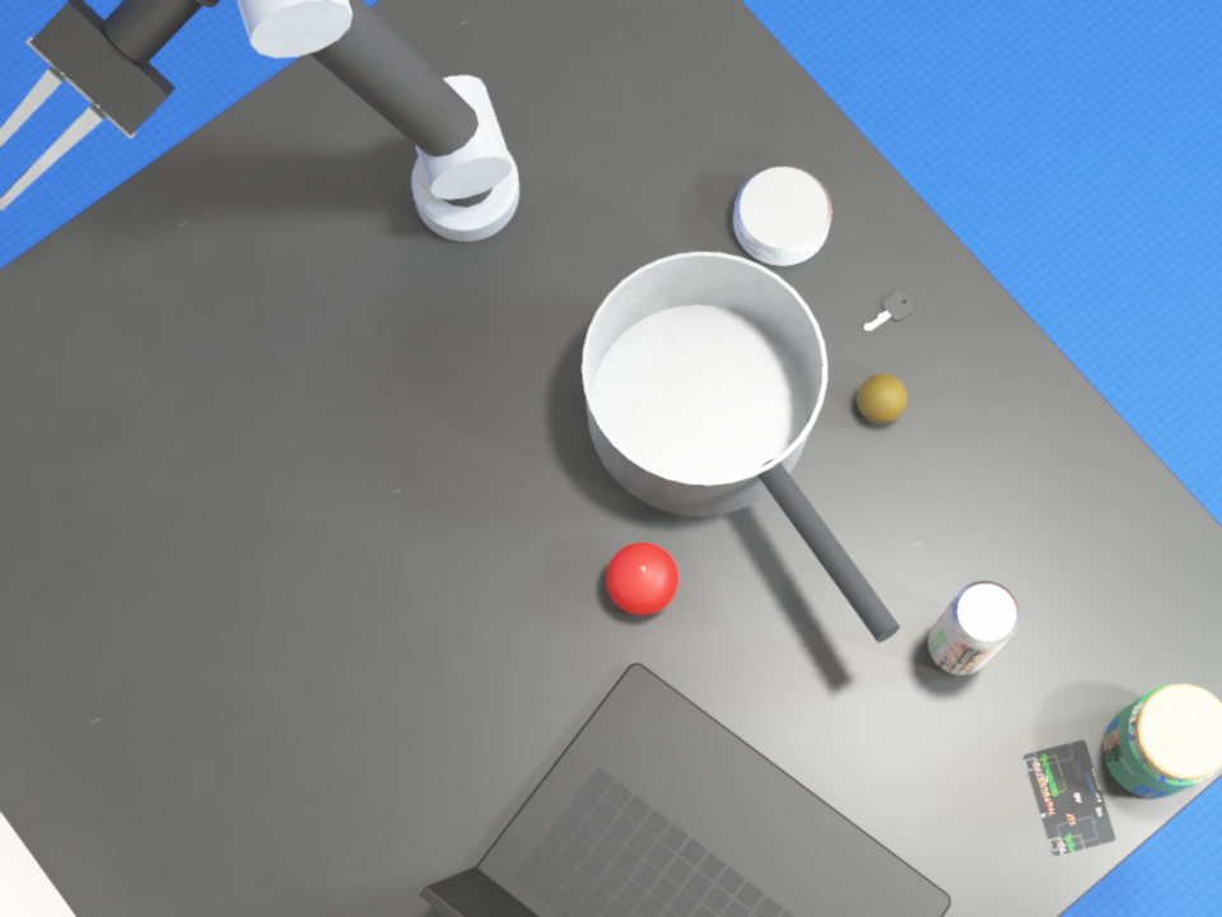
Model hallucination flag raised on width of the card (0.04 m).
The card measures 0.05 m across.
